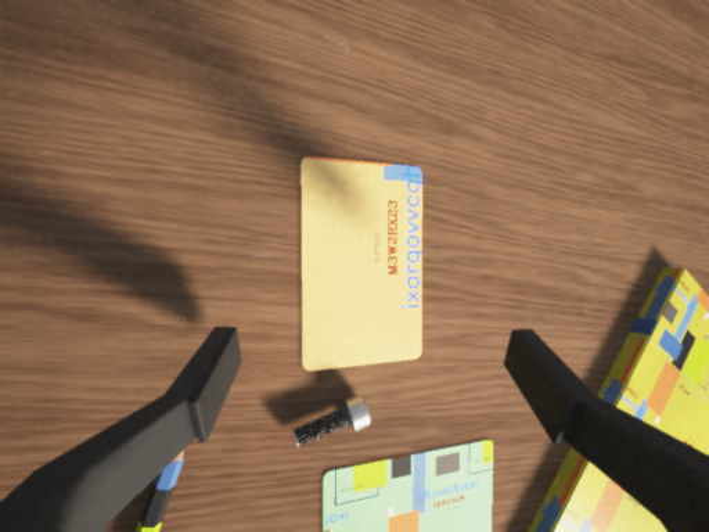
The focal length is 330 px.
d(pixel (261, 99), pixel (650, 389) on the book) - 249 mm.
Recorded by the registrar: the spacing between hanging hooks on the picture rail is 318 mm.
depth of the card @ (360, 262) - 141 mm.
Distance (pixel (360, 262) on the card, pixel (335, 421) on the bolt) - 64 mm.
